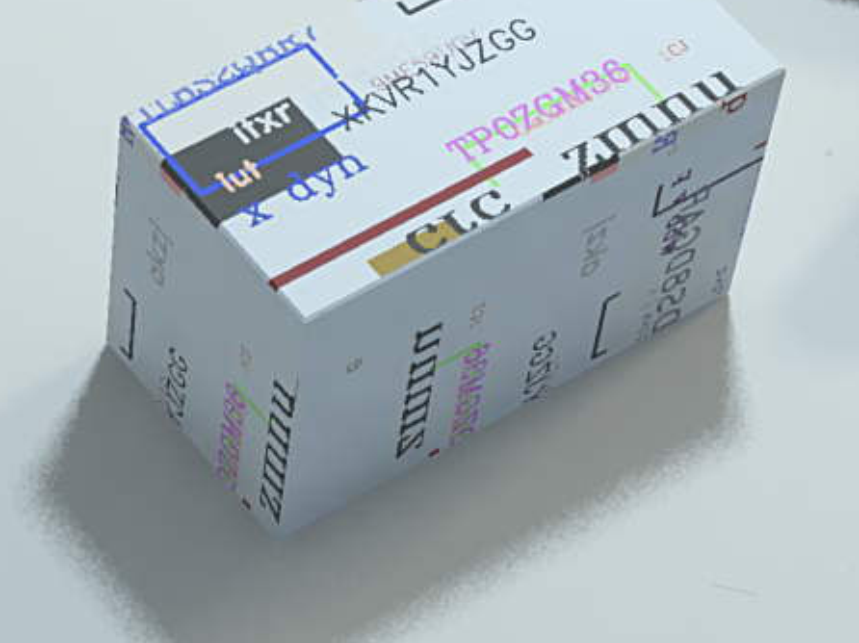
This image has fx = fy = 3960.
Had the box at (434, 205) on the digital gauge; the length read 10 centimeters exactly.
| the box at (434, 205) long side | 10 centimeters |
